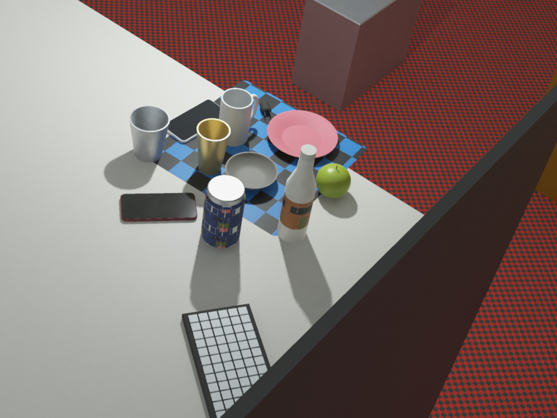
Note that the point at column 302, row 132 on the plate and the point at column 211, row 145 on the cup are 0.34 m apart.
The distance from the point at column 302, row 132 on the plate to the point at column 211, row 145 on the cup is 0.34 m.
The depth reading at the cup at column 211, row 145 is 2.33 m.
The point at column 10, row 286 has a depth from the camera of 2.09 m.
